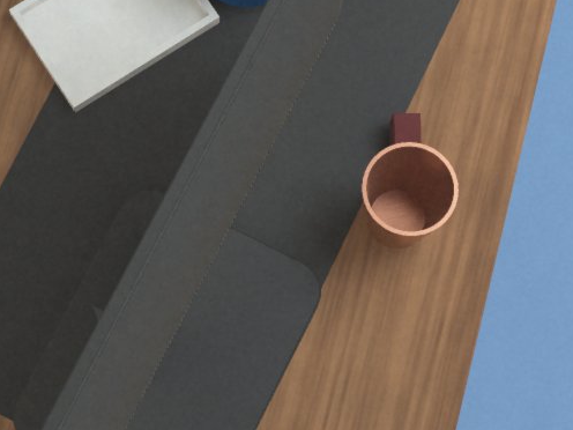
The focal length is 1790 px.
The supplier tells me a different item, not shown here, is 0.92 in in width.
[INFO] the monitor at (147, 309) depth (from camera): 41.5 in.
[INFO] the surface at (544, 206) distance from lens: 85.9 in.
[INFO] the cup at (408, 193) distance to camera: 55 in.
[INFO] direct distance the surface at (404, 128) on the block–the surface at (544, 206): 32.8 in.
